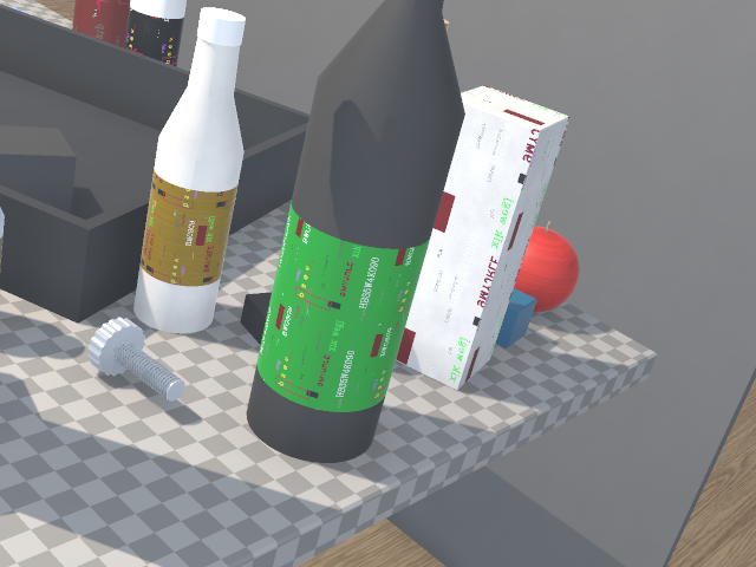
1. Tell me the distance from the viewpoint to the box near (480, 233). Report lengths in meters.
0.715
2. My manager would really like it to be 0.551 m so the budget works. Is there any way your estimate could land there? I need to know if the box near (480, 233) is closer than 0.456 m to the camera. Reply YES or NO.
NO
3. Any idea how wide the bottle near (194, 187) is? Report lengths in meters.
0.058
